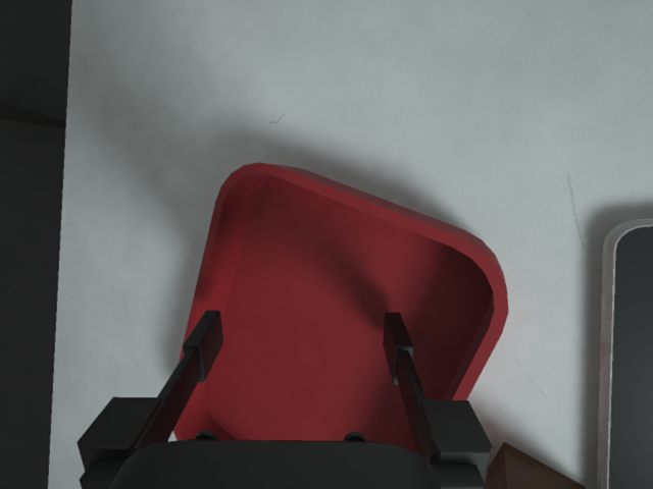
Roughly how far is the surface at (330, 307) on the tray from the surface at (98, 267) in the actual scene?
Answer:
7.3 inches
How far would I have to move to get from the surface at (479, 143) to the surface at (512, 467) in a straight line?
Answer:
5.1 inches
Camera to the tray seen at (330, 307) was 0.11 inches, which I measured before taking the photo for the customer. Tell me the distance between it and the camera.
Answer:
About 6.9 inches, going by the photo. Is 0.11 inches a typo?
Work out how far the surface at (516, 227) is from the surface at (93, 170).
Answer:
10.3 inches
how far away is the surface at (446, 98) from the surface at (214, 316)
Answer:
5.2 inches
